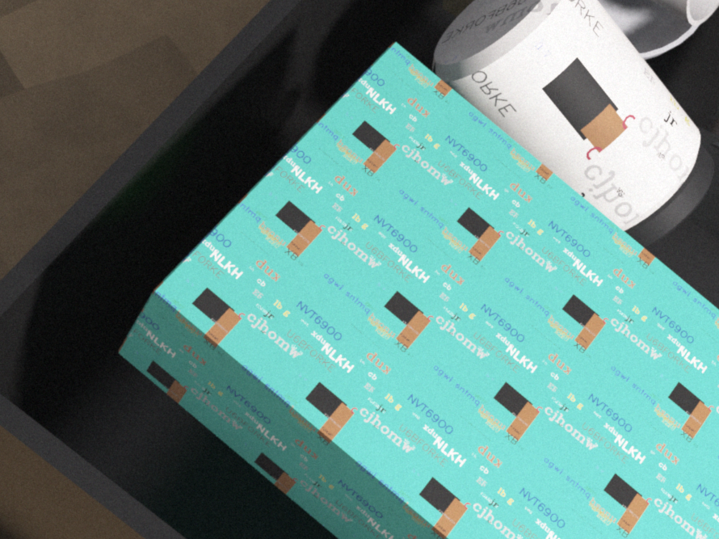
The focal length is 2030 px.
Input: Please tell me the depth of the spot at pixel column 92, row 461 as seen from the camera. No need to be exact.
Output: 103 cm
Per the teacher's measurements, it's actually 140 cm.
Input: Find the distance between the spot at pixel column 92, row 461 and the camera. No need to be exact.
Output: 140 cm
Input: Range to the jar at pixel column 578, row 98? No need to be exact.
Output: 133 cm
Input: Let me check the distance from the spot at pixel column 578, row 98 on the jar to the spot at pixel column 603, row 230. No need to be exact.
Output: 11 cm
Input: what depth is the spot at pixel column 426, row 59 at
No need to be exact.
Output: 159 cm
